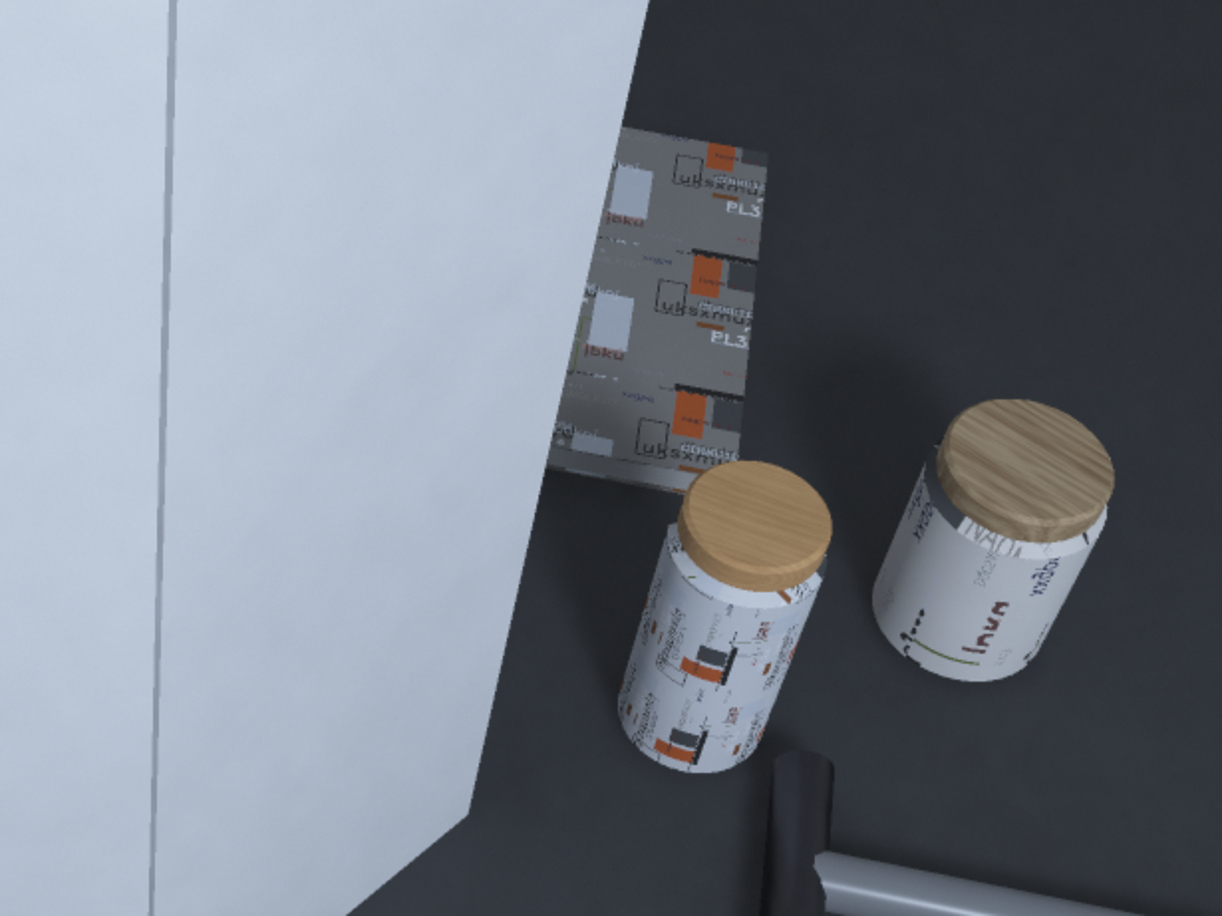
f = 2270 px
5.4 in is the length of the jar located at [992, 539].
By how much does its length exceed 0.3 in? 5.1 in
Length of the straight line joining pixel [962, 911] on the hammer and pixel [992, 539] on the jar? 6.7 in
